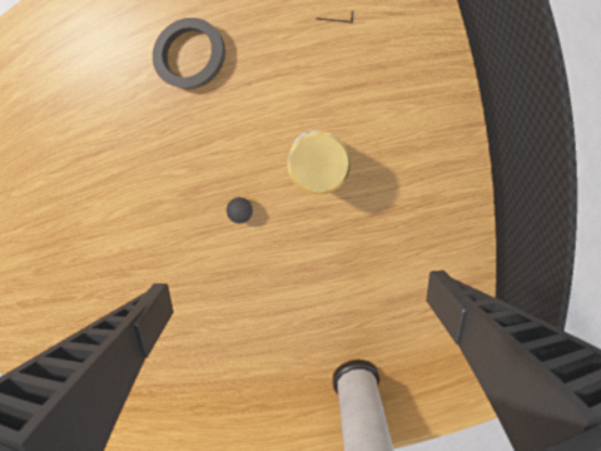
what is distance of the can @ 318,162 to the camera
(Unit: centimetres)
approximately 38.5 cm
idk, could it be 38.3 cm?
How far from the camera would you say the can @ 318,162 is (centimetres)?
approximately 38.5 cm
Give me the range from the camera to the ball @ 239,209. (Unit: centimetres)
approximately 47.4 cm
